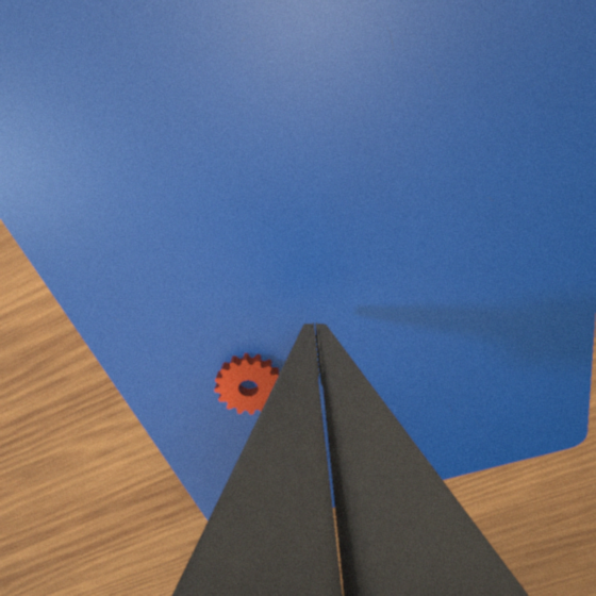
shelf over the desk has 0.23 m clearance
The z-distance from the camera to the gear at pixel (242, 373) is 0.185 m.
